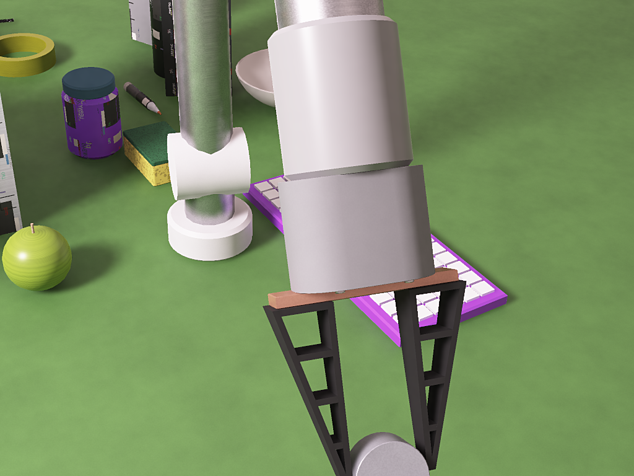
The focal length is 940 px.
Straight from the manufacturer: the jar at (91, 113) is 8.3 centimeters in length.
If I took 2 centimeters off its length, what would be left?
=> 6.3 centimeters.
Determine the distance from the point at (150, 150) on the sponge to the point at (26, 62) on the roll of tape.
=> Approx. 25.2 centimeters.
